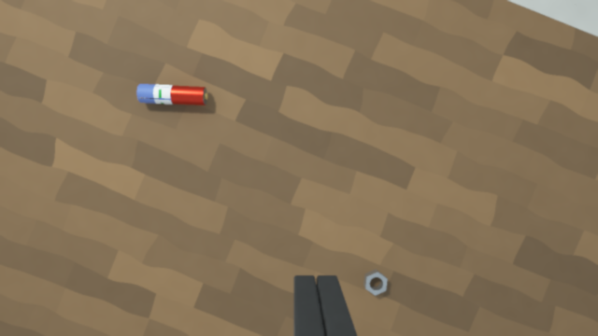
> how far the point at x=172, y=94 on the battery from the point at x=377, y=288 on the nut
21.7 cm
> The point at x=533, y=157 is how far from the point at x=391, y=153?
11.3 cm
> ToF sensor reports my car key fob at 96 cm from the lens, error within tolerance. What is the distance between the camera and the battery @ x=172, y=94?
28.6 cm
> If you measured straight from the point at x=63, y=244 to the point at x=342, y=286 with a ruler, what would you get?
22.4 cm
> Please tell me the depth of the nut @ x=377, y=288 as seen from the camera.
29.8 cm
